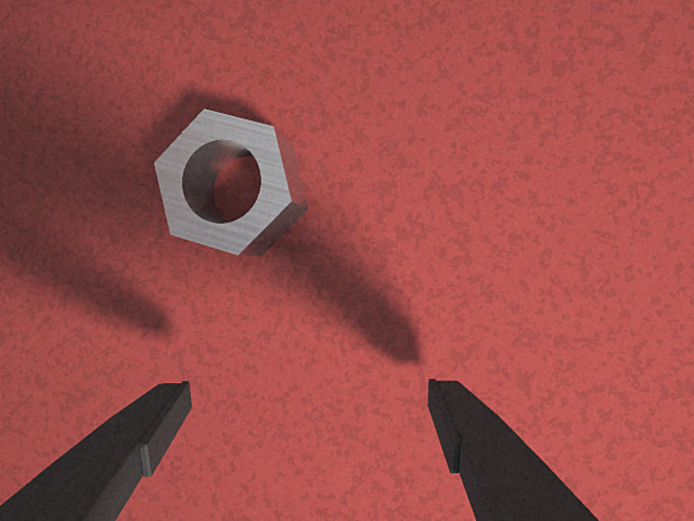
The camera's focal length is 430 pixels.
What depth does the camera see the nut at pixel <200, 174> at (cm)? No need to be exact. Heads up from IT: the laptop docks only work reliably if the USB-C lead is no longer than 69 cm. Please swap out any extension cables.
about 14 cm
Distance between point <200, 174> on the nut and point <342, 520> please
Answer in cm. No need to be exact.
about 12 cm
